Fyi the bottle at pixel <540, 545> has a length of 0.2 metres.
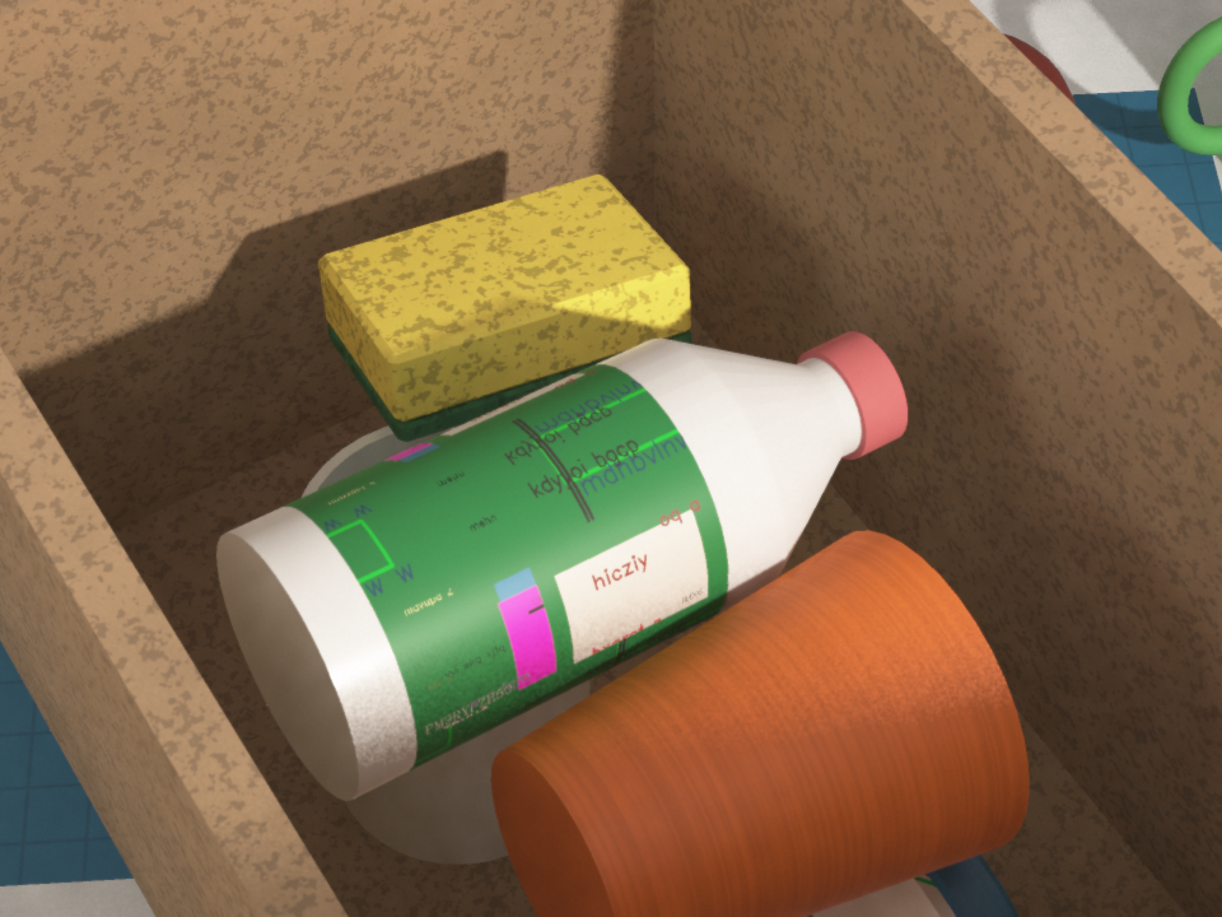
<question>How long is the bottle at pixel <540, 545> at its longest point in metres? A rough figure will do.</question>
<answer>0.2 metres end to end.</answer>
